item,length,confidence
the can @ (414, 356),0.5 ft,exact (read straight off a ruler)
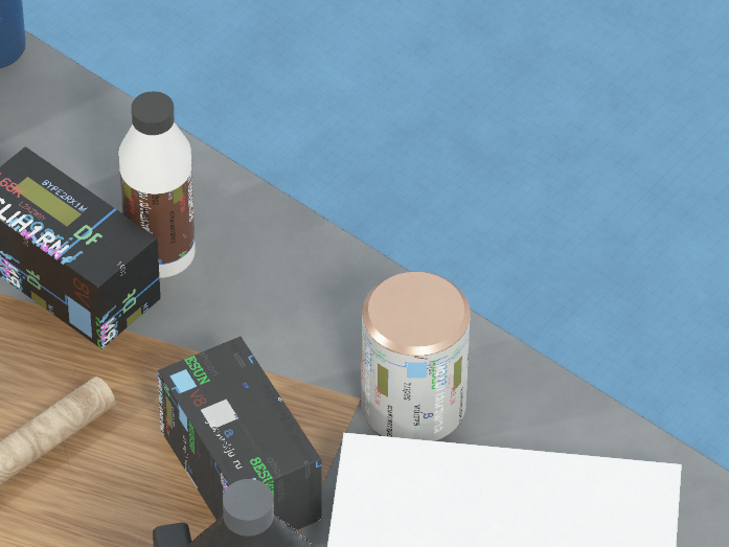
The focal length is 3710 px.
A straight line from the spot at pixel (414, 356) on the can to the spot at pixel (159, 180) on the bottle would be 1 ft long.
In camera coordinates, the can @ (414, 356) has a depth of 10.5 ft.
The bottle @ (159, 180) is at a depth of 10.9 ft.
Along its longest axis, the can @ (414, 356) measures 0.5 ft.
